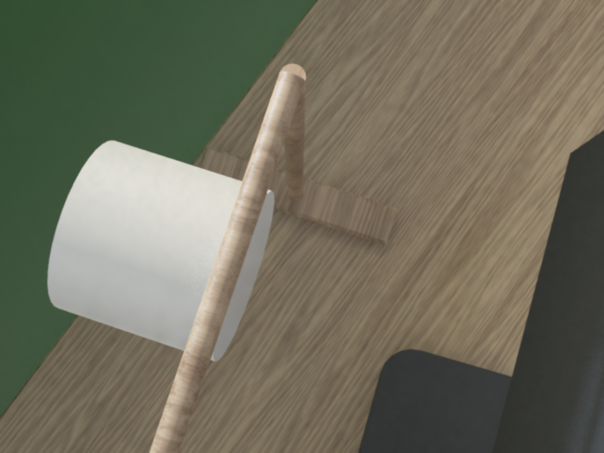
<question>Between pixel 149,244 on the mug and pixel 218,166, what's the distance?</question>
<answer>329mm</answer>
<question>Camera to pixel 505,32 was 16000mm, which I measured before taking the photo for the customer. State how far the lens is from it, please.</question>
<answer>That 16000mm doesn't fit this picture. I'd estimate 801mm.</answer>
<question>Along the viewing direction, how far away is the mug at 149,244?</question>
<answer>450mm</answer>
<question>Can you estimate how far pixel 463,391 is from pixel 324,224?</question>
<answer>168mm</answer>
